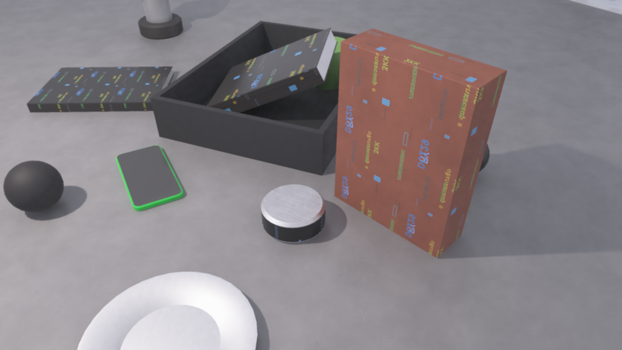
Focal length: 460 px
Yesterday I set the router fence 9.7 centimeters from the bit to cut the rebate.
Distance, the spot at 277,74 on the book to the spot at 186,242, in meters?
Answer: 0.334
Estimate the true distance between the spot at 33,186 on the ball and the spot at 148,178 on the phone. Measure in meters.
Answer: 0.149
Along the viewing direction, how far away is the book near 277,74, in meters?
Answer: 0.775
